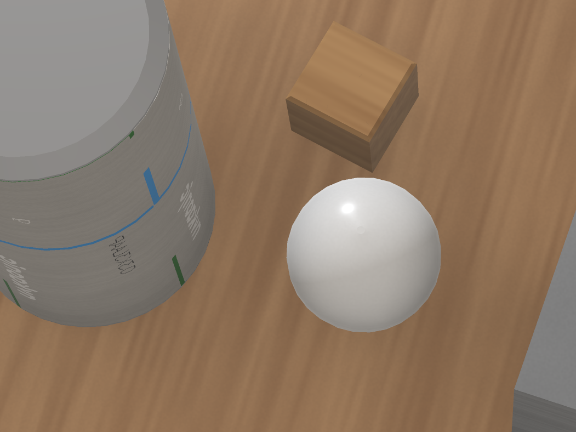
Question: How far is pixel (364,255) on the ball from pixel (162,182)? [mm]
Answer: 60 mm

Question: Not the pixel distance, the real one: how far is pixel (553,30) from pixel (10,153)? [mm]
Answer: 192 mm

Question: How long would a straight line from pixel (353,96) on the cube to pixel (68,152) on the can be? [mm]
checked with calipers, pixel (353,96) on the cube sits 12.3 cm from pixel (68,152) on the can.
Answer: 123 mm

